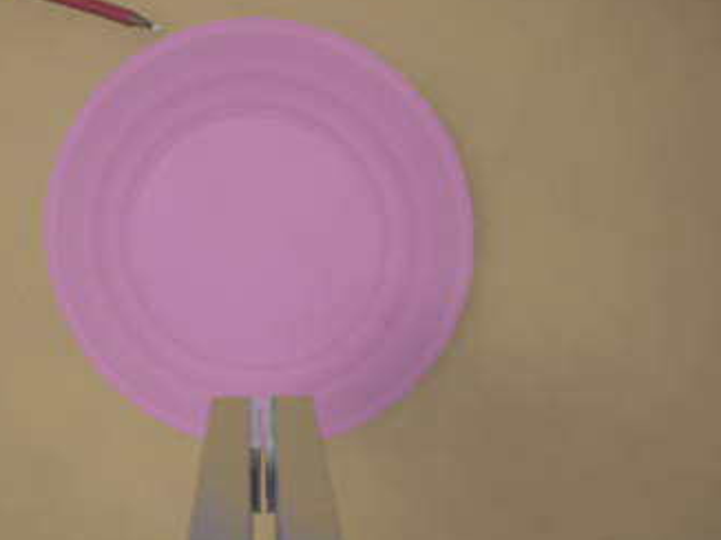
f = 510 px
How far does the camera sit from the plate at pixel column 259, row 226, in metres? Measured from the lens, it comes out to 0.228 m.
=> 0.228 m
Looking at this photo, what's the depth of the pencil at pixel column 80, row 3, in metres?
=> 0.199 m
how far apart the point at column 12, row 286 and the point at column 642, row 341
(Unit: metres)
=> 0.348 m
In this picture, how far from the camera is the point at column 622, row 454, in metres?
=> 0.26 m
